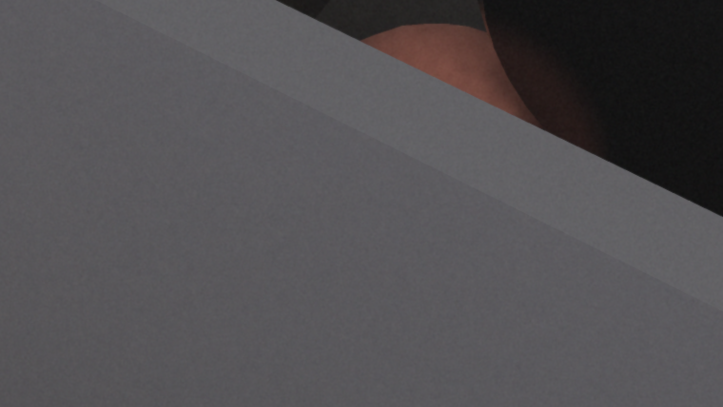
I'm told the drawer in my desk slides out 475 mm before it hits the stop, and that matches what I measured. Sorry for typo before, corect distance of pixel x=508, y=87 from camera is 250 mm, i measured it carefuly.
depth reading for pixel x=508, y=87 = 250 mm
